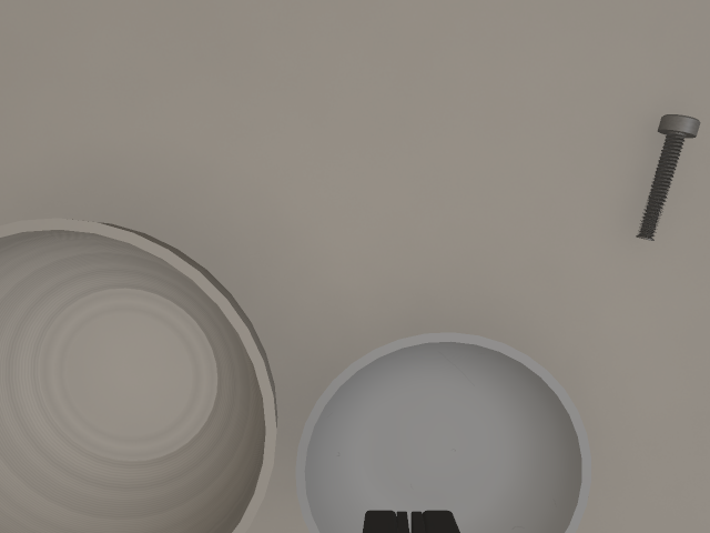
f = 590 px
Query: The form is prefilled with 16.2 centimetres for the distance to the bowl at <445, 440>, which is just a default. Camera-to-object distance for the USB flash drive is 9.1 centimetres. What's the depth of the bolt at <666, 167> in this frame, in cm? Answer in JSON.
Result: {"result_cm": 18.9}
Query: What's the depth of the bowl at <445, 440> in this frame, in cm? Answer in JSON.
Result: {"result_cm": 20.6}
